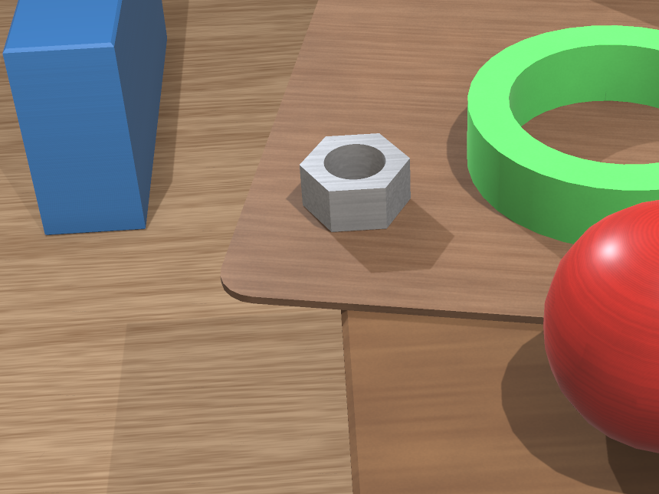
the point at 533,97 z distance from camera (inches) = 19.5
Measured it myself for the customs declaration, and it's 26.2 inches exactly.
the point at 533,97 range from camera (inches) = 26.2
